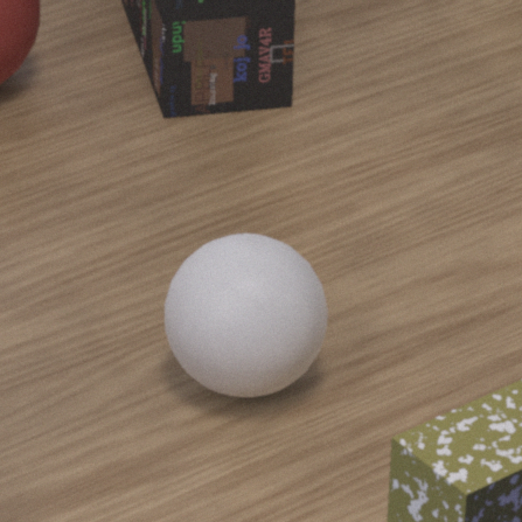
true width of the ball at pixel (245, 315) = 5.5 cm
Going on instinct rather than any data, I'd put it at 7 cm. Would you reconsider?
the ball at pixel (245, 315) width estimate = 5.5 cm
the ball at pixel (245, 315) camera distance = 90.2 cm
